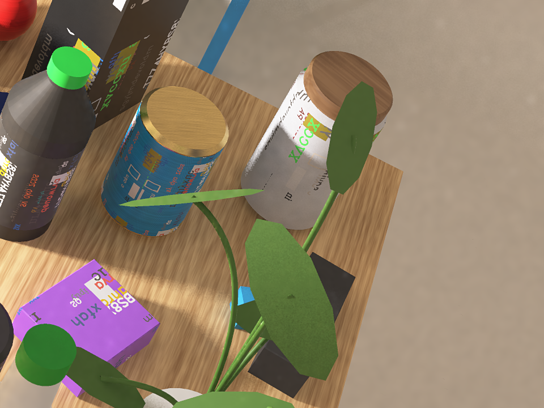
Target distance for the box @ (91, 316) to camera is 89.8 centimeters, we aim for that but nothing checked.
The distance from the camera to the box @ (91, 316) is 107.2 centimeters.
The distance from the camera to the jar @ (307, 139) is 117.5 centimeters.
